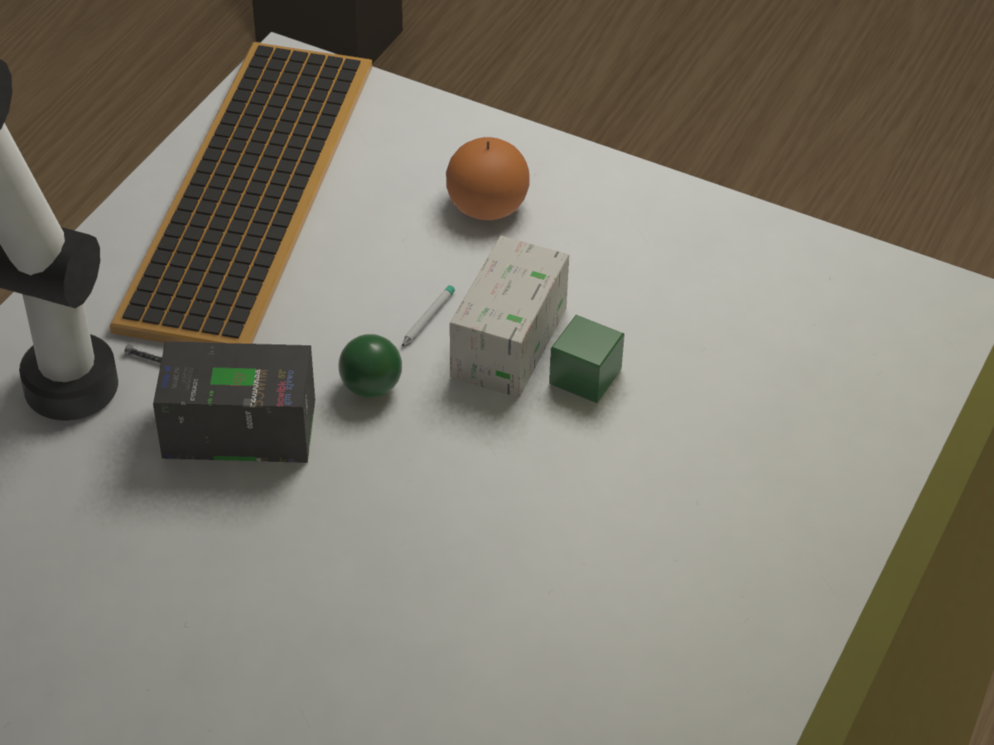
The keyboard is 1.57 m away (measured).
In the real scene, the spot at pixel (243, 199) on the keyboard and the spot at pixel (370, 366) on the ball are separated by 0.23 m, point to point.
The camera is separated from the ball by 1.41 m.
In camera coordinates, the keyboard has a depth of 1.57 m.
